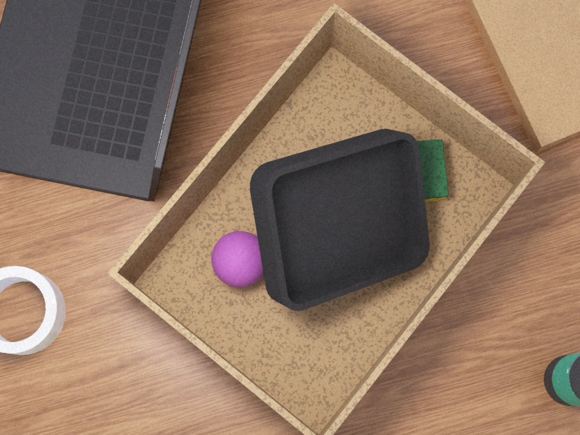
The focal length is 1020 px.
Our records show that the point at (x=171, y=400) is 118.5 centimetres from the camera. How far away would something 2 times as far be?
237 centimetres
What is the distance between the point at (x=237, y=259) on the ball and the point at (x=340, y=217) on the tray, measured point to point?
12.4 centimetres
